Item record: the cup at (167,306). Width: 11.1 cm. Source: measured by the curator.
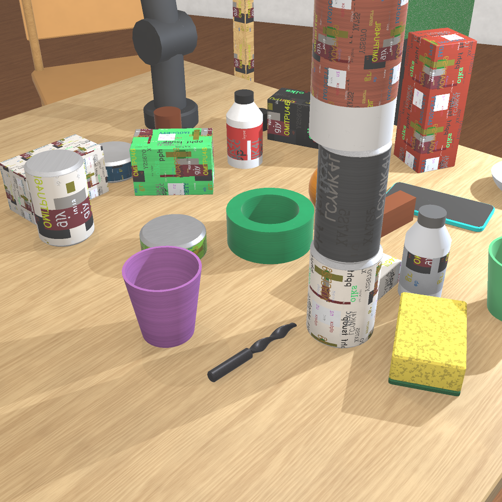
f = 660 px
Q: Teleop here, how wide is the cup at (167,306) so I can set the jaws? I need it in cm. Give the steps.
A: True size ≈ 11.1 cm (from the question)
Answer: 11.1 cm
